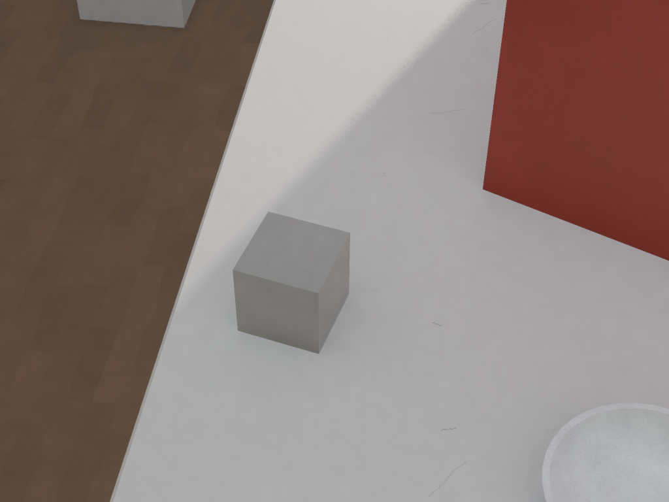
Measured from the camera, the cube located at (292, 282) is 517 millimeters away.
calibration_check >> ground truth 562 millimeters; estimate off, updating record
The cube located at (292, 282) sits 562 millimeters from the camera.
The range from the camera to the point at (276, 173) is 690 millimeters.
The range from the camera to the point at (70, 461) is 1591 millimeters.
